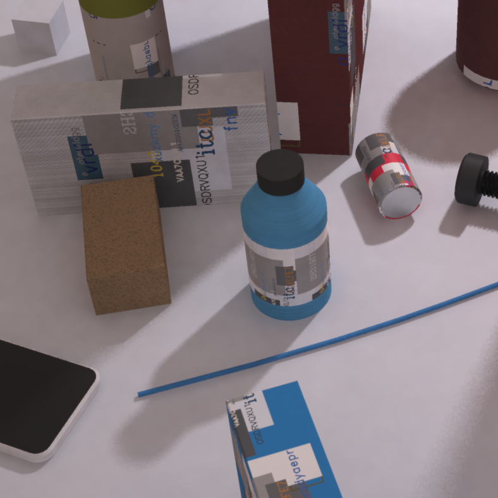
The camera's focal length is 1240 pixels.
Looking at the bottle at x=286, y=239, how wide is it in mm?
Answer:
55
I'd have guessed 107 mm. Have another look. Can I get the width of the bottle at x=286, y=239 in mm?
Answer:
55
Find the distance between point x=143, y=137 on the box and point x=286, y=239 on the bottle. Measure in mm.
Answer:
153
